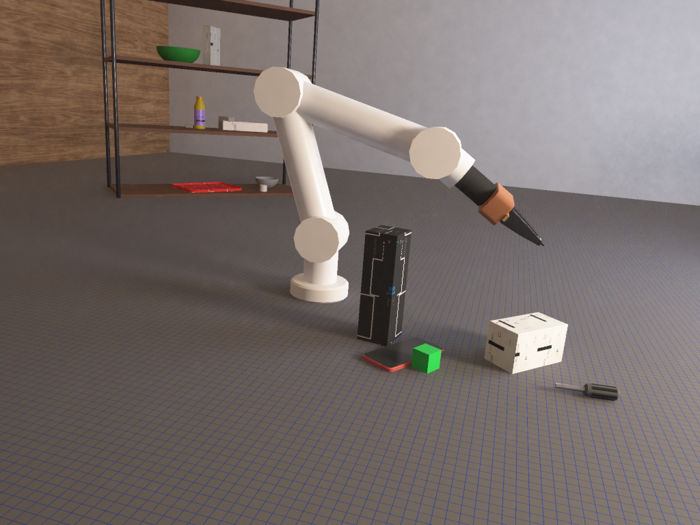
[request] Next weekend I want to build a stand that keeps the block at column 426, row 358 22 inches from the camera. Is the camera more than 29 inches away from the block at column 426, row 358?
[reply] yes
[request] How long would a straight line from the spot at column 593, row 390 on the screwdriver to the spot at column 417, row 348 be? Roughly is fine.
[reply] ~11 inches
